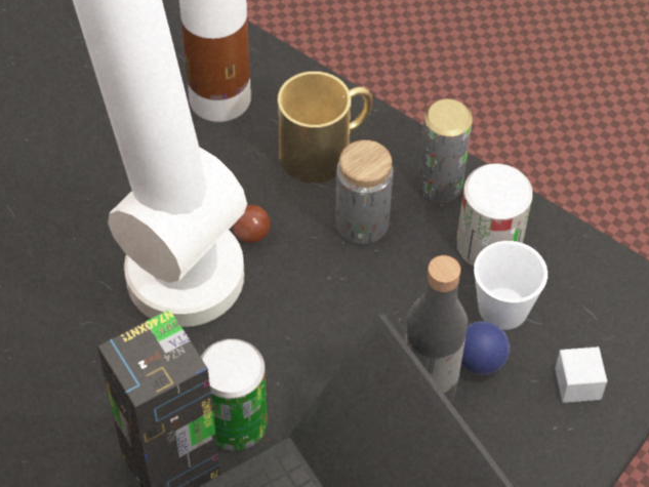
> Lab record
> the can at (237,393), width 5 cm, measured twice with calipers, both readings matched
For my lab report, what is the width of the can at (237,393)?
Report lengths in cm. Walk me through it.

Real size = 5.0 cm (your figure)
So the width is 5.0 cm.
